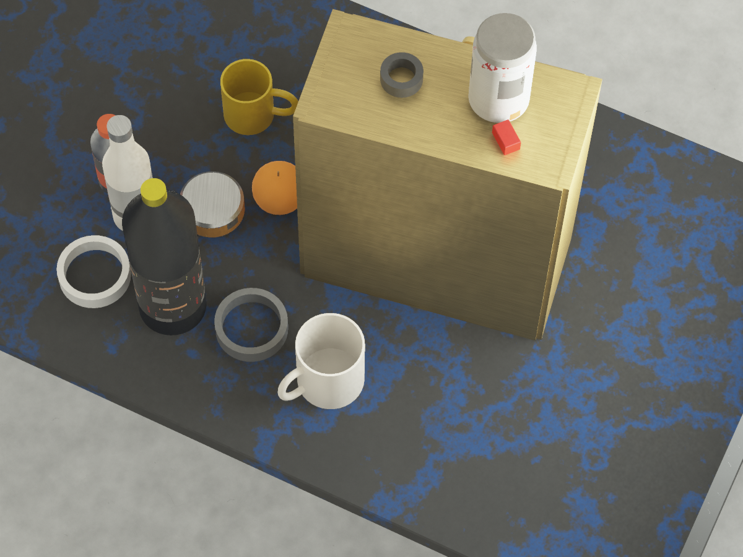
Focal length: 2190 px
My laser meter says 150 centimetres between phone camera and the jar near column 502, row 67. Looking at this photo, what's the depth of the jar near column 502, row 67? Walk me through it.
Depth = 150.0 cm (your figure)
Answer: 150.0 cm
